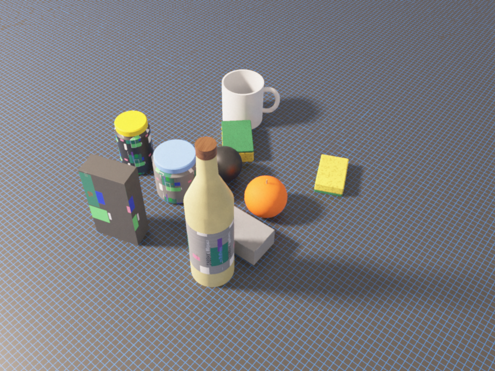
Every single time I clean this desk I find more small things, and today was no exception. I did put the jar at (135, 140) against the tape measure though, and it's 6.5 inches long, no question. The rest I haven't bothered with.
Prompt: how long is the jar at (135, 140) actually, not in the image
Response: 6.5 inches

